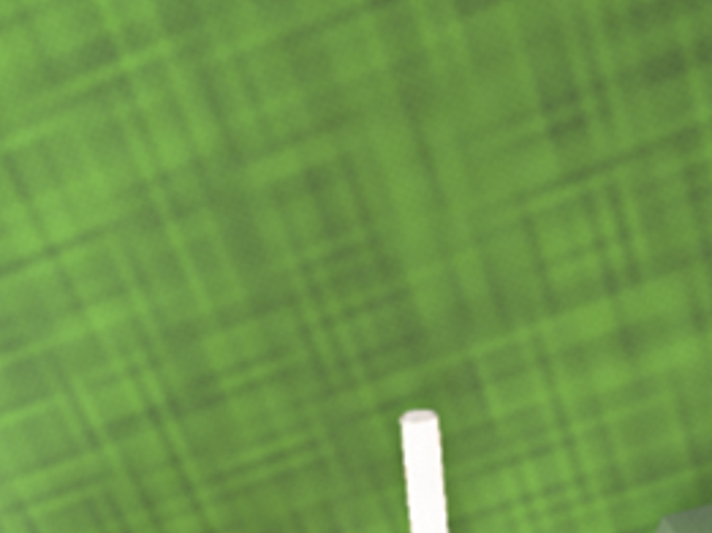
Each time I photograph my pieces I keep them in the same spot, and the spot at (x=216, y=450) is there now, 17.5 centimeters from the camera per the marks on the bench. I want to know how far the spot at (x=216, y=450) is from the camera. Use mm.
175

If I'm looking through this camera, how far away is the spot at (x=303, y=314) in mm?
171

